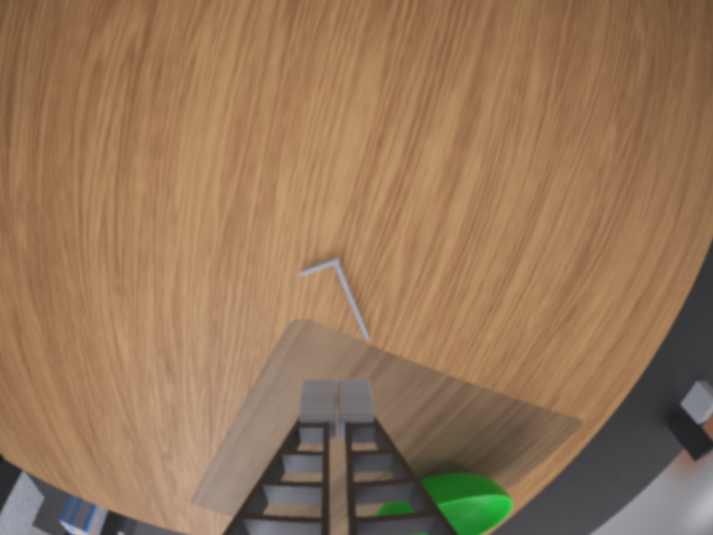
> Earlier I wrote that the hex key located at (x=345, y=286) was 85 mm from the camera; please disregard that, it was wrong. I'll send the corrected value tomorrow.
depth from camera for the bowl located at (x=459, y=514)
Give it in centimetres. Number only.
28.7
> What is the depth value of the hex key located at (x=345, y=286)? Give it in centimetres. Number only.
17.4
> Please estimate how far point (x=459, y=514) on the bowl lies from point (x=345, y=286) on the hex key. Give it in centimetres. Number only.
29.8
